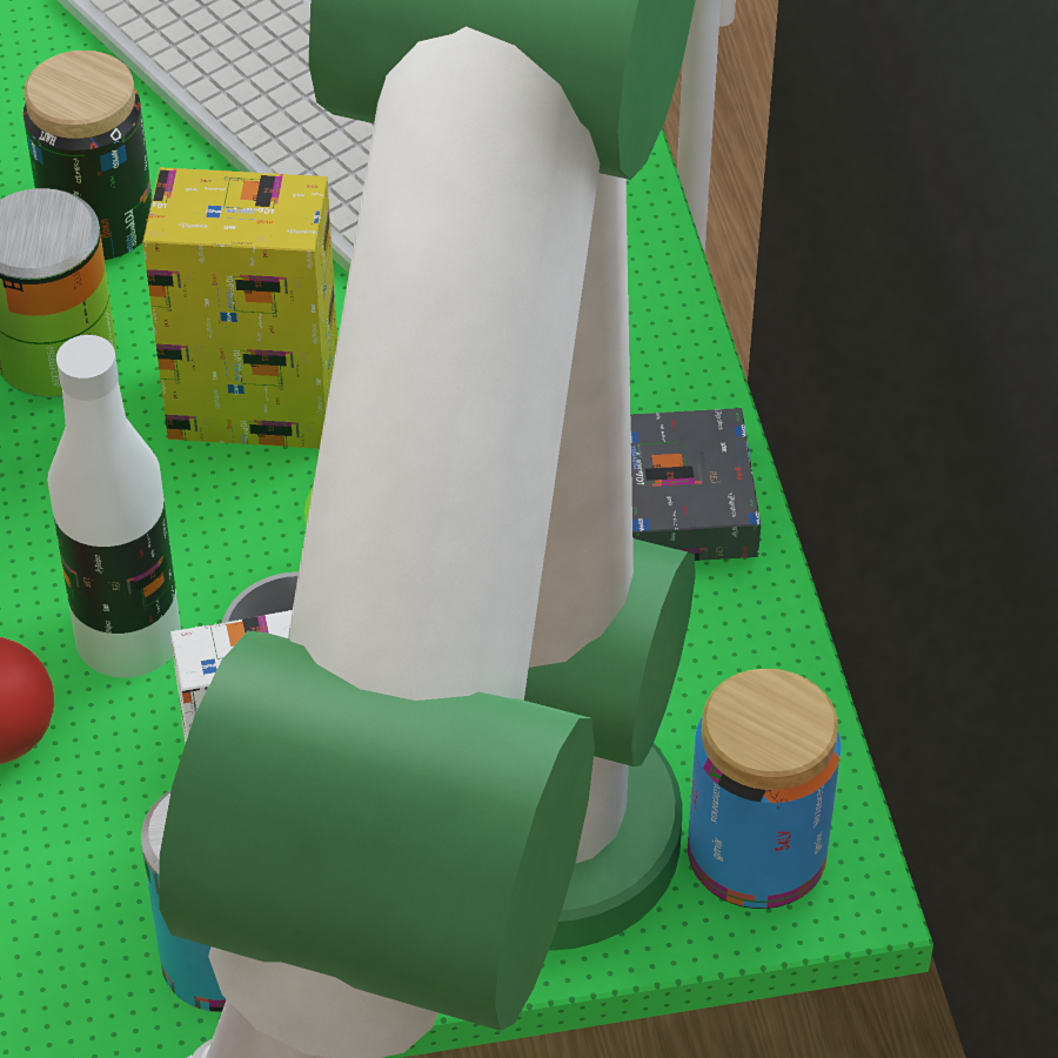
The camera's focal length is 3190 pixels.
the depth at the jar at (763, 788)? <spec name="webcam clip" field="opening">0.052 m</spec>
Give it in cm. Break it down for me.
Physical span: about 7.1 cm
Edges: (693, 779), (834, 797)
Apparent span = sqrt((834 - 693)^2 + (797 - 779)^2) = 142 px
Depth = focal length * physical span / apparent span = 3190 * 7.1 / 142 = 159.5 cm
